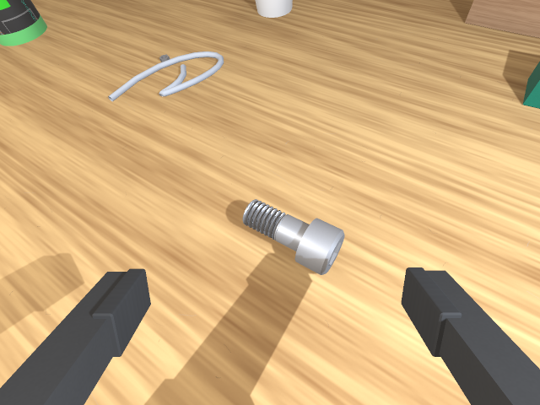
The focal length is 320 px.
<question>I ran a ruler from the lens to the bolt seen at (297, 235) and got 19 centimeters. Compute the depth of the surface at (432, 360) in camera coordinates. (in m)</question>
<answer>0.167 m</answer>
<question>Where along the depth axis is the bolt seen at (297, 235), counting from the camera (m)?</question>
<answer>0.19 m</answer>
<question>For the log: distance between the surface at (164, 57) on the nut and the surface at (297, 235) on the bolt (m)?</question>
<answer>0.283 m</answer>
